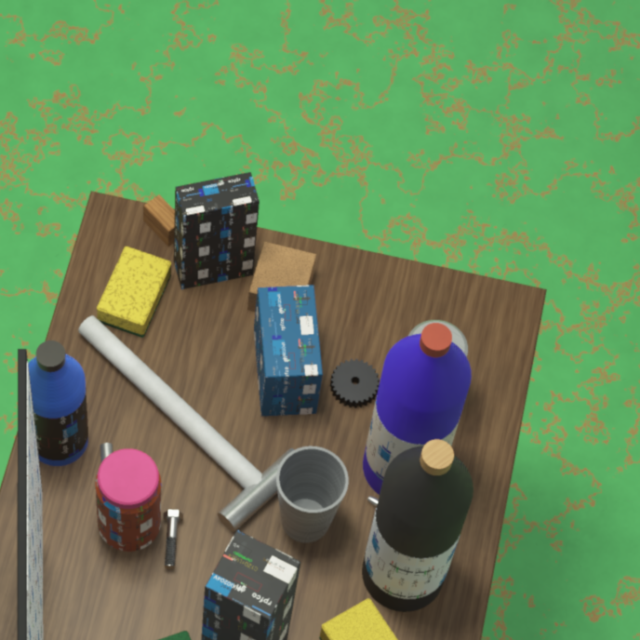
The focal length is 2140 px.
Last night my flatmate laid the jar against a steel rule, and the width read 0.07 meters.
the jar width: 0.07 meters
